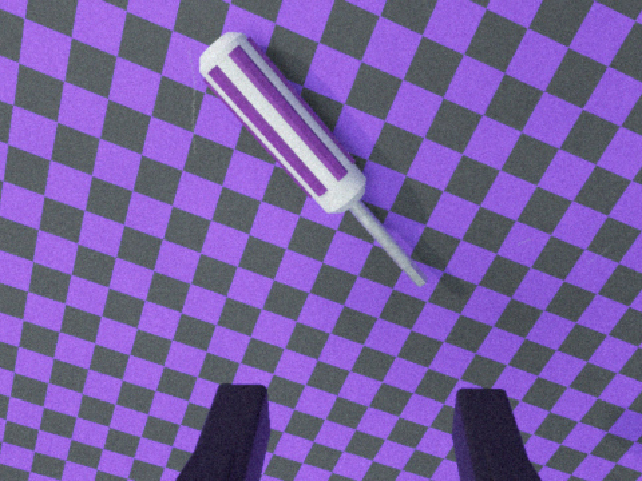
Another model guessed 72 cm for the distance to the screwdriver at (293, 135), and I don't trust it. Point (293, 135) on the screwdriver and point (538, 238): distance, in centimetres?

My estimate is 9.7 cm.

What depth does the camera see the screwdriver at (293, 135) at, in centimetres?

Close to 16.6 cm.

